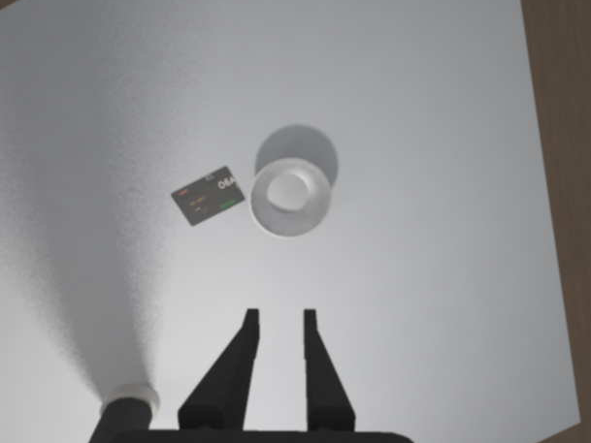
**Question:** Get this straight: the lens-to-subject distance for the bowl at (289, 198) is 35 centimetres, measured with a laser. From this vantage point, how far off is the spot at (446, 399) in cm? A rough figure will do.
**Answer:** The depth is 52 centimetres.

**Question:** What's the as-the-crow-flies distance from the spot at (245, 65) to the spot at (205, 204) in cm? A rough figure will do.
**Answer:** I get 15 centimetres.

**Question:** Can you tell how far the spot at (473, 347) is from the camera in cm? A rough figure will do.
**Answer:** 48 centimetres.

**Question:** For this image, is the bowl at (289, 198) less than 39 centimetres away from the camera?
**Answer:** yes

